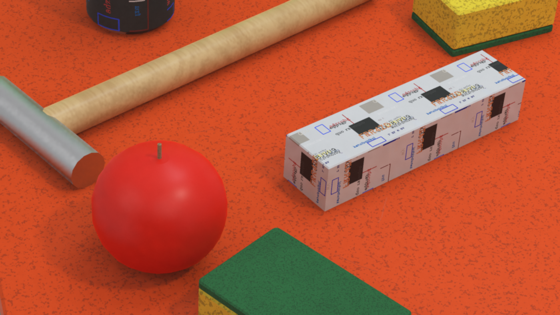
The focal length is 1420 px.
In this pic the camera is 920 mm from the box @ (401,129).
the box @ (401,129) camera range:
920 mm
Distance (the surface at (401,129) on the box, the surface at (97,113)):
204 mm
